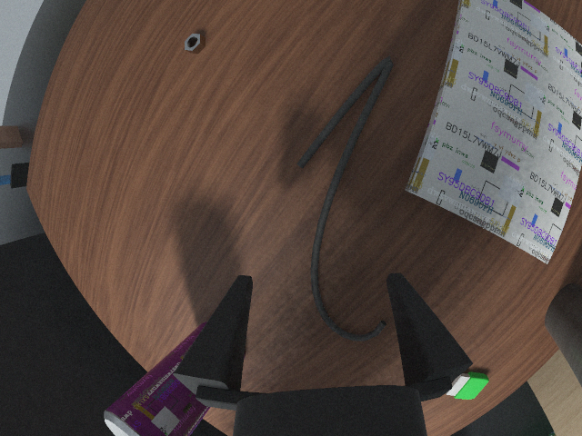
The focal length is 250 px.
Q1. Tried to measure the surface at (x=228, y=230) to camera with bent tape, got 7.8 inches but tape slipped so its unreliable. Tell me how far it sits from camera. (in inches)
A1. 7.5 inches.

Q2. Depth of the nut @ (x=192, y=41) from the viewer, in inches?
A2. 6.6 inches.

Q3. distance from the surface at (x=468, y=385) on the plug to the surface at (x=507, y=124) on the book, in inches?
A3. 8.4 inches.

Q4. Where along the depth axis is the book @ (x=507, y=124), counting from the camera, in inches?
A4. 4.4 inches.

